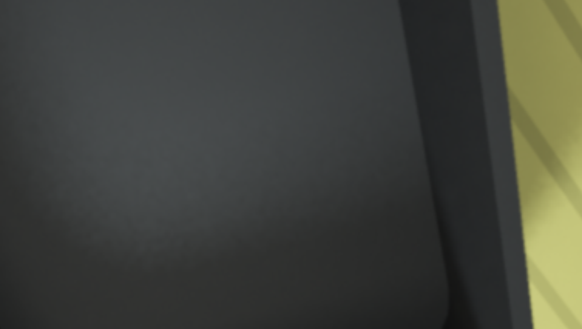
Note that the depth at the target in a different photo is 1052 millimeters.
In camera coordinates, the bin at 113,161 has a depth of 277 millimeters.
